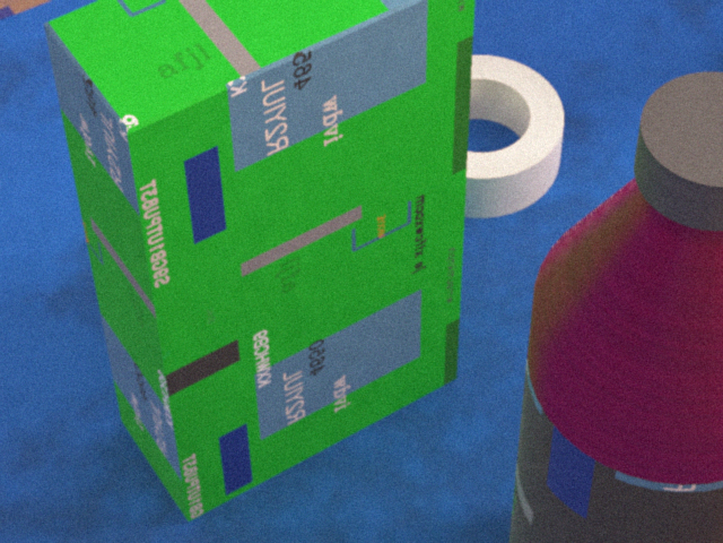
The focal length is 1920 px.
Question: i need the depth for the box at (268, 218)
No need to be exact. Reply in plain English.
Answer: Roughly 0.46 m.

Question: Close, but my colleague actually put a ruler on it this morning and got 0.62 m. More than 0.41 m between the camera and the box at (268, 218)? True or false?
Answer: true

